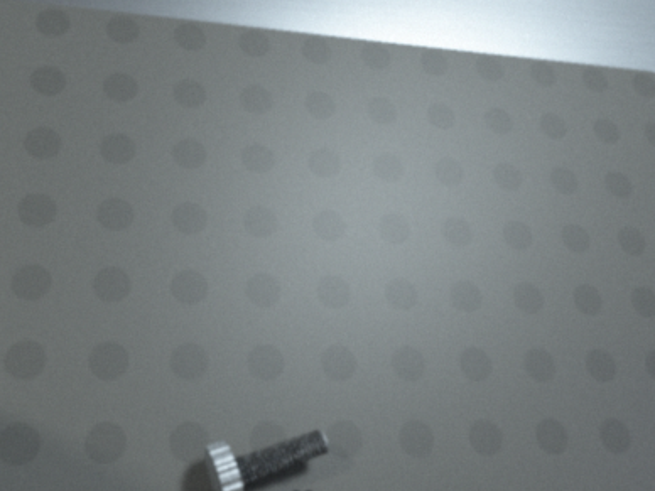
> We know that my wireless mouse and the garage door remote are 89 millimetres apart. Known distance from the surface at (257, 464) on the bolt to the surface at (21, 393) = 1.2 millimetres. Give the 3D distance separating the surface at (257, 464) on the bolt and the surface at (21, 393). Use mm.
That 1.2 millimetres doesn't fit this picture. I'd estimate 54 millimetres.
